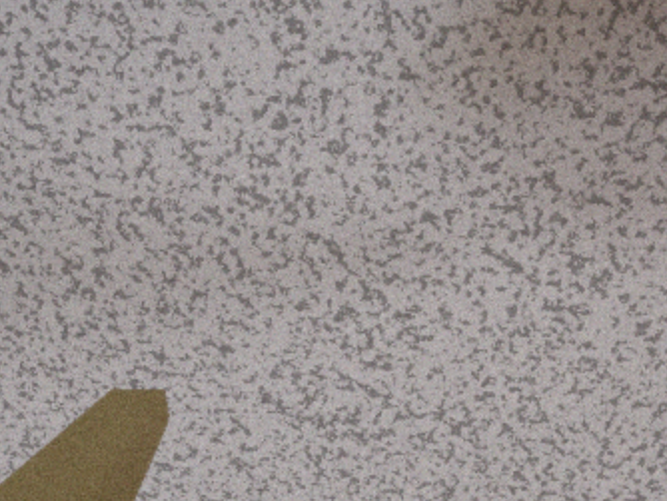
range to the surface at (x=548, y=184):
155 mm
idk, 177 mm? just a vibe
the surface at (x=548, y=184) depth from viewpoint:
155 mm
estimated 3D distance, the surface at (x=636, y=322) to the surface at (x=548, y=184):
39 mm
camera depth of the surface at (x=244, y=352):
187 mm
